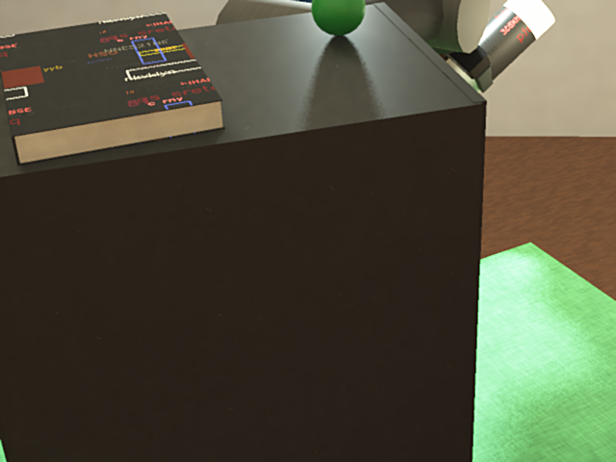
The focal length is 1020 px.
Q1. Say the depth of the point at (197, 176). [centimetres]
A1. 80.9

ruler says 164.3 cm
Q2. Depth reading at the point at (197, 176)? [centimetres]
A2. 164.3

